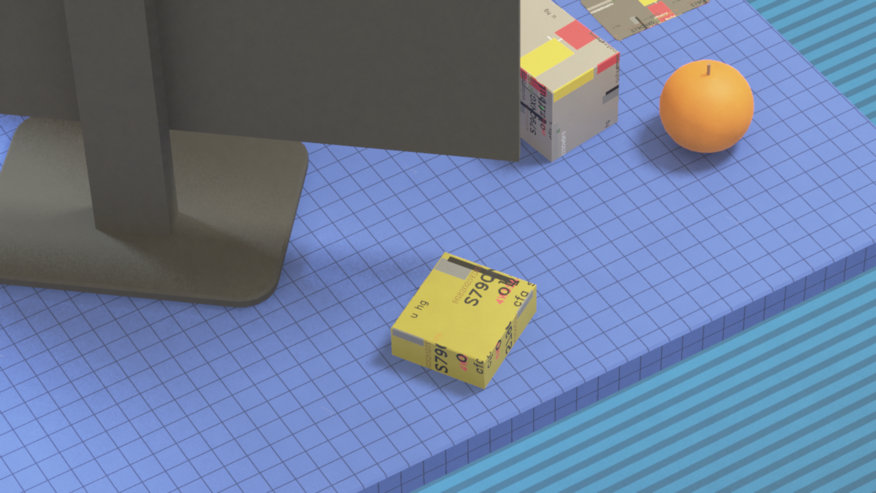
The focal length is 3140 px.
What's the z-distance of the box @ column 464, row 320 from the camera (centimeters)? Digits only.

215

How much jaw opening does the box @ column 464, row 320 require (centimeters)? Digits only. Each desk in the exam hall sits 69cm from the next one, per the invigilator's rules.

8

